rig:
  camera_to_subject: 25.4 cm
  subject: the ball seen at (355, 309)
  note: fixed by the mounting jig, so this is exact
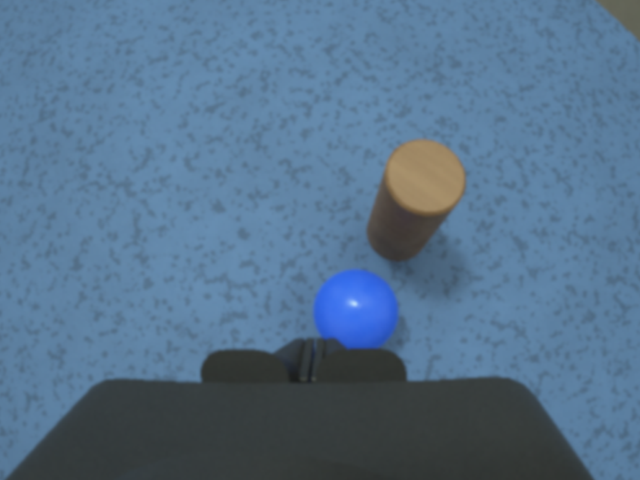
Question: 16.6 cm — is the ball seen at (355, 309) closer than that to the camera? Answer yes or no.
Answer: No.

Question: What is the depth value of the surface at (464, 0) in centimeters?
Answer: About 37.3 cm.

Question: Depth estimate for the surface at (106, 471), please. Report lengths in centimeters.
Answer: About 7.8 cm.

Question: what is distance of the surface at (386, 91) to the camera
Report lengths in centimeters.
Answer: About 34.5 cm.

